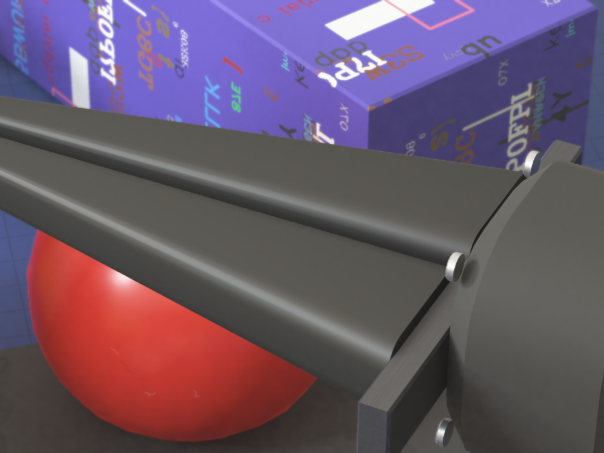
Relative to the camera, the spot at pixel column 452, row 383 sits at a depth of 396 mm.
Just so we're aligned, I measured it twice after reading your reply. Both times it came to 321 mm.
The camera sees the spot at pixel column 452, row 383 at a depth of 321 mm.
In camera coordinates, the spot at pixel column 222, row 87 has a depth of 496 mm.
